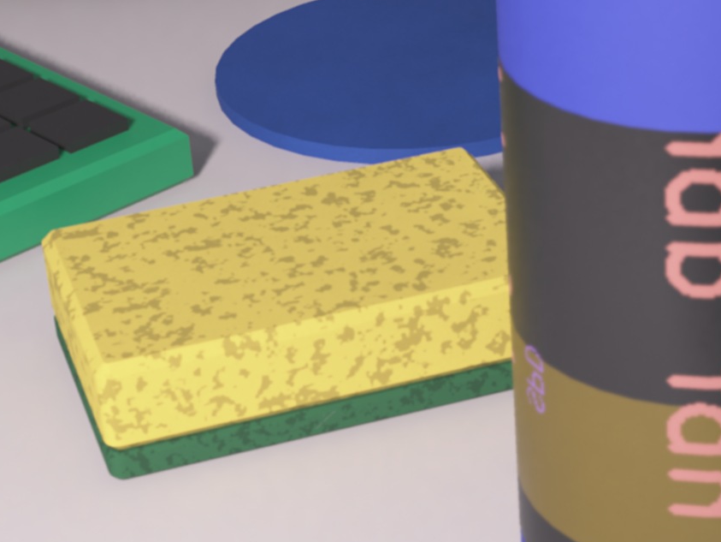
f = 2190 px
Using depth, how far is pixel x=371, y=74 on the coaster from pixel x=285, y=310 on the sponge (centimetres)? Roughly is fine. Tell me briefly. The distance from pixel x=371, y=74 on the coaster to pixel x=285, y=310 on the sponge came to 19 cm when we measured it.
19 cm
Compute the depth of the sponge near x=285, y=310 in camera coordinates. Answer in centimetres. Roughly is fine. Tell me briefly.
Depth: 51 cm.
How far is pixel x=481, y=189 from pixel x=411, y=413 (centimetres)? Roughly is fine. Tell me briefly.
7 cm
